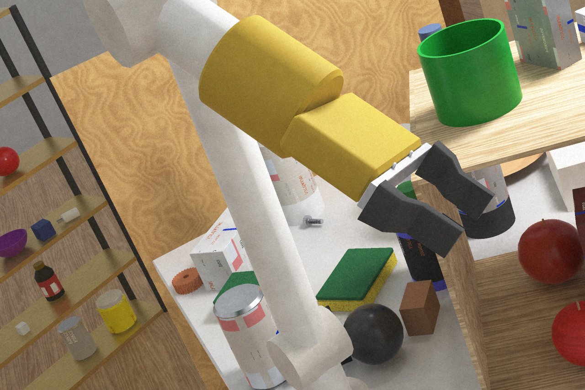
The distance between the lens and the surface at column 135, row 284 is 2947 millimeters.
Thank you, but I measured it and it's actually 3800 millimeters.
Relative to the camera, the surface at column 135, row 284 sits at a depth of 3800 millimeters.
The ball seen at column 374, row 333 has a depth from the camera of 1369 millimeters.
